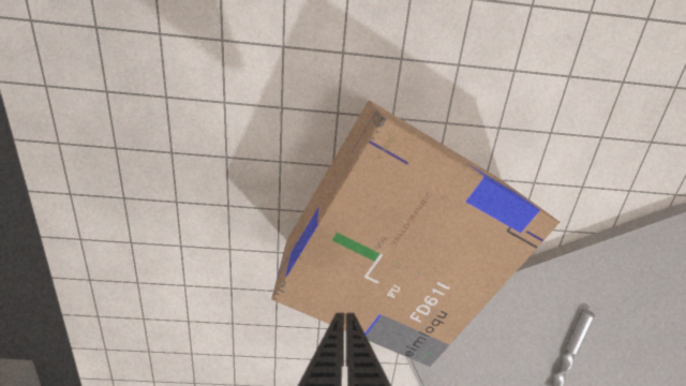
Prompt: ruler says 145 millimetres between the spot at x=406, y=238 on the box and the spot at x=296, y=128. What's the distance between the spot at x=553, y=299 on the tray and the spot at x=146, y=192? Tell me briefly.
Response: 463 millimetres

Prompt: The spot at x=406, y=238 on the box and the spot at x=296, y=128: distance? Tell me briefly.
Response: I get 145 millimetres.

